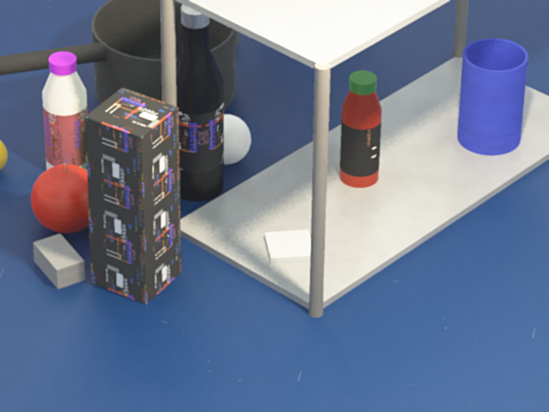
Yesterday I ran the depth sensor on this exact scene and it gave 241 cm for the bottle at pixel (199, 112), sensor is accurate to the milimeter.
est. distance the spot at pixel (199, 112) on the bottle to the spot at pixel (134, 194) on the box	19 cm.
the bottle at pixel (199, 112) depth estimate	241 cm.
